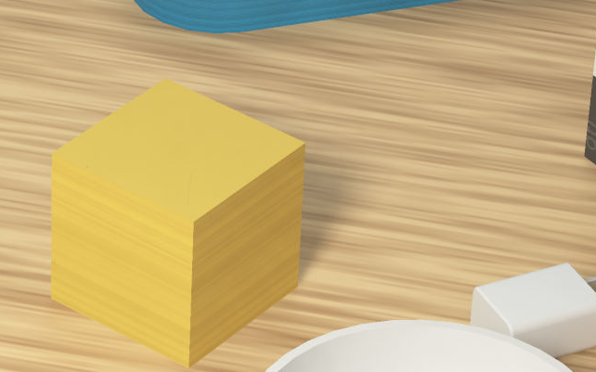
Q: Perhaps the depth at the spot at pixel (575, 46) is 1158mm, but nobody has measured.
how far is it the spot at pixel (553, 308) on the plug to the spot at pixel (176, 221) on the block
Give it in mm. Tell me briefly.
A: ~119mm
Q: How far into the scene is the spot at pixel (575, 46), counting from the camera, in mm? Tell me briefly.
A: That's 1248mm.
